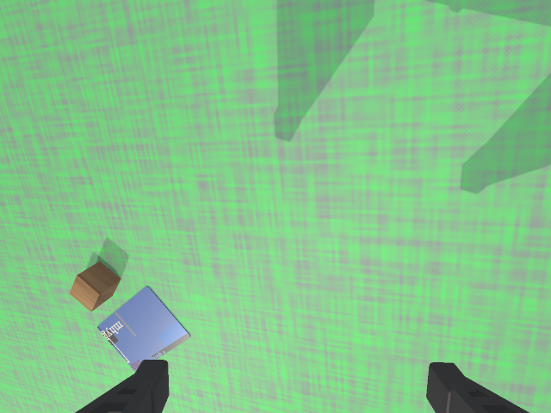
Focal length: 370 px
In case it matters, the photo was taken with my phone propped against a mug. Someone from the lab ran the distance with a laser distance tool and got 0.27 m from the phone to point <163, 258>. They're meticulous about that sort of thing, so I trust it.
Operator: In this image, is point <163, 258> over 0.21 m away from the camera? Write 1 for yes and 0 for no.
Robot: 1
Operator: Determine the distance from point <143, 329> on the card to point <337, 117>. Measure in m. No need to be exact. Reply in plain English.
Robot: In the real scene, point <143, 329> on the card and point <337, 117> are separated by 0.23 m, point to point.
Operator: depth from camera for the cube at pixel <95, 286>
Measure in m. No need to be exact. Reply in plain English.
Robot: Seen from the camera, the cube at pixel <95, 286> lies at a depth of 0.28 m.
